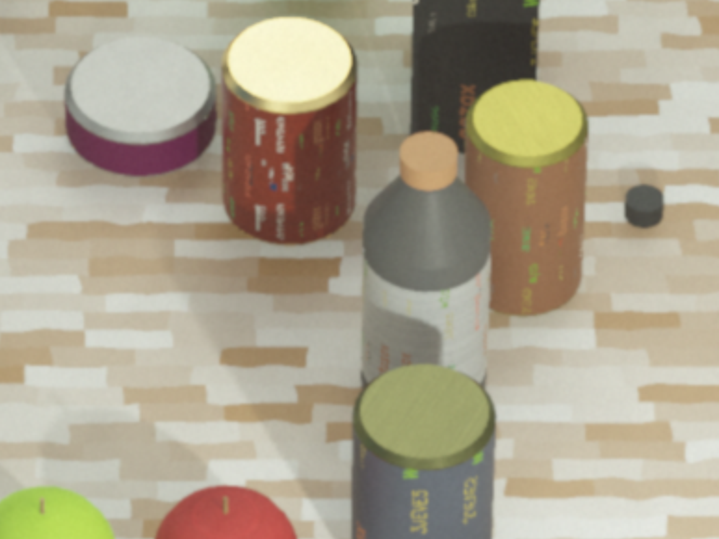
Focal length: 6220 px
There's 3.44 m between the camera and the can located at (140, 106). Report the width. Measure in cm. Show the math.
Depth = 344.0 cm (as stated)
Opposite edges: (65, 107), (216, 107)
Size in pixels = 216 − 65 = 151 px
Actual size = depth × size in pixels / focal length = 344.0 × 151 / 6220 = 8.4 cm
